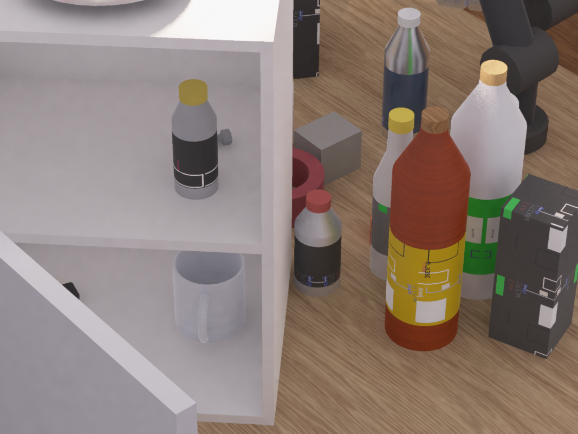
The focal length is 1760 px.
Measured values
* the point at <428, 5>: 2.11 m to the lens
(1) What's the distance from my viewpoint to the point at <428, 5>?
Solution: 2.11 m.
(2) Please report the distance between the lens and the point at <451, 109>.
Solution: 1.94 m.
